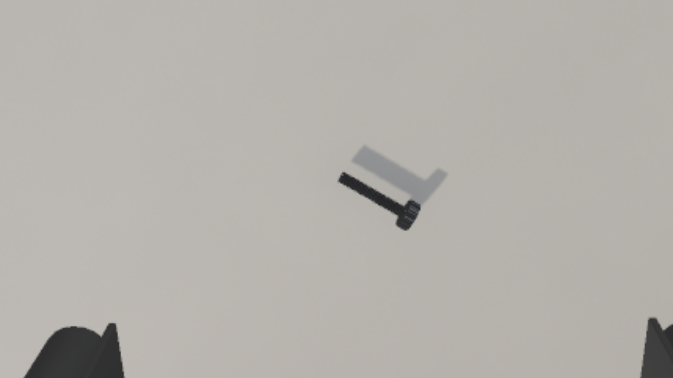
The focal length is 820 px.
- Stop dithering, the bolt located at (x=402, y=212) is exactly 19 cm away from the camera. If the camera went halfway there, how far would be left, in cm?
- 9.5 cm
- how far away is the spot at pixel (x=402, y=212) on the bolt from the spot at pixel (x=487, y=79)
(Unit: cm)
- About 3.6 cm
